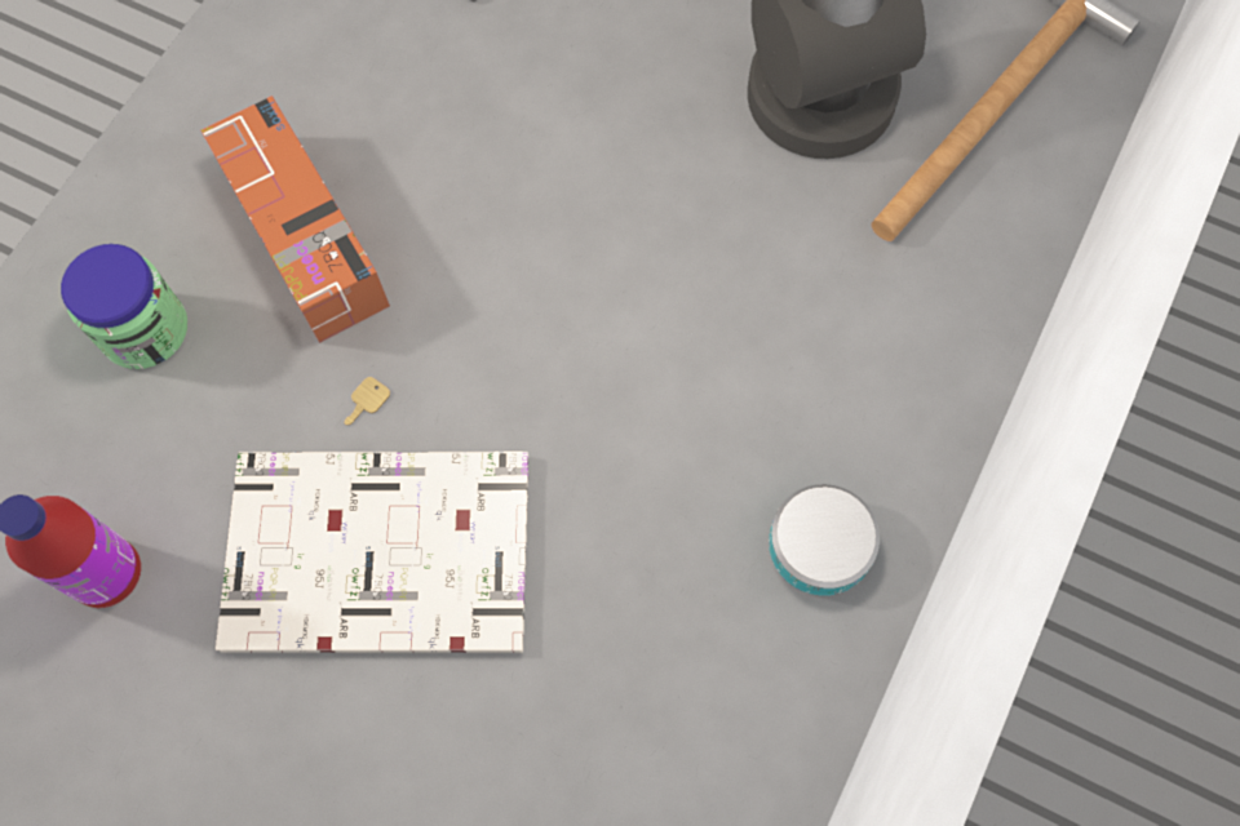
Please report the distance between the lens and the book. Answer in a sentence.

In camera coordinates, the book has a depth of 104 centimetres.

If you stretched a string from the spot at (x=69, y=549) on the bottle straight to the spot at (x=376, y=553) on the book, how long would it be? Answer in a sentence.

A string stretched from the spot at (x=69, y=549) on the bottle to the spot at (x=376, y=553) on the book would measure 23 centimetres.

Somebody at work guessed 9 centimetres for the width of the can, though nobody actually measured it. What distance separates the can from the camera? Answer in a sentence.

Relative to the camera, the can sits at a depth of 102 centimetres.

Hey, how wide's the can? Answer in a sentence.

For the can, the width is 8 centimetres.

